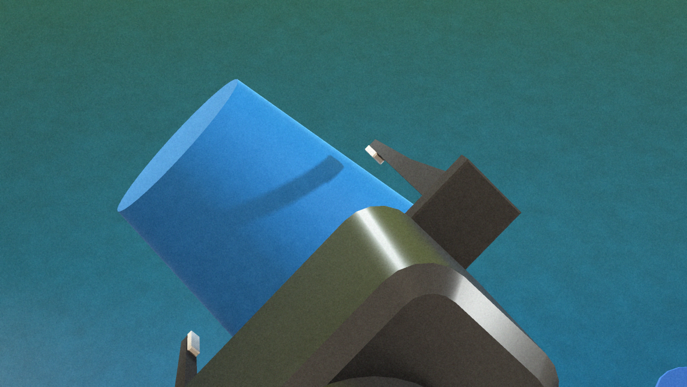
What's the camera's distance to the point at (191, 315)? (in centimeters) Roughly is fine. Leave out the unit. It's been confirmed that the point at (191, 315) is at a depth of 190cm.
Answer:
190
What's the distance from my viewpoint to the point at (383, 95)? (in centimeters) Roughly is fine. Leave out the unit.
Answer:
258
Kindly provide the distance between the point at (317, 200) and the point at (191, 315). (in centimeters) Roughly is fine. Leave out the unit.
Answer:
167
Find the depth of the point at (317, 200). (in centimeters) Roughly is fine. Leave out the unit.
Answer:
29
